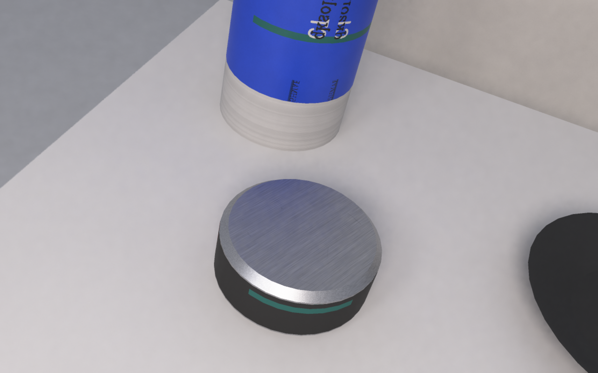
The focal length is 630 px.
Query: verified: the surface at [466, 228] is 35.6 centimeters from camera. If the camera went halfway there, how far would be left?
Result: 17.8 centimeters
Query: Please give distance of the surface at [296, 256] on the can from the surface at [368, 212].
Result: 8.8 centimeters
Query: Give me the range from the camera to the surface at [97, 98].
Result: 143.5 centimeters
